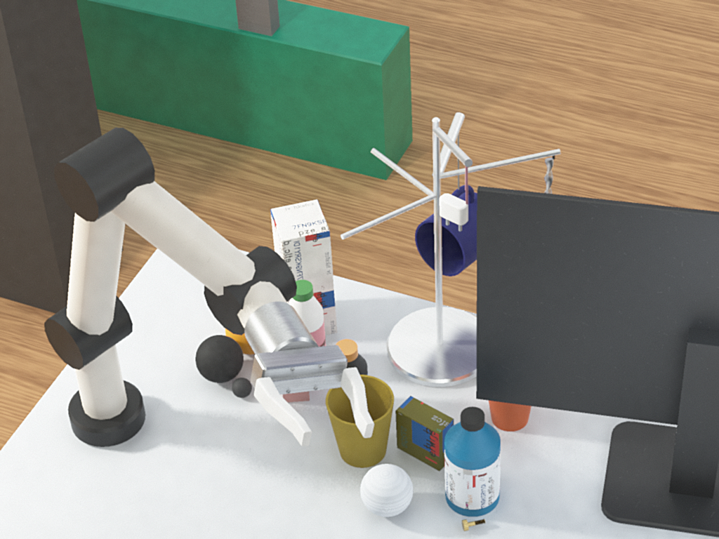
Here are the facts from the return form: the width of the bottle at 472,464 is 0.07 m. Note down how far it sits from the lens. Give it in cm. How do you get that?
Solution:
Actual size = 7.0 cm (as stated)
Endpoints: (444, 461), (500, 461)
Size in pixels = 500 − 444 = 56 px
Focal length ≈ 1690 px
Depth = focal length × actual size / size in pixels = 1690 × 7.0 / 56 = 211.2 cm
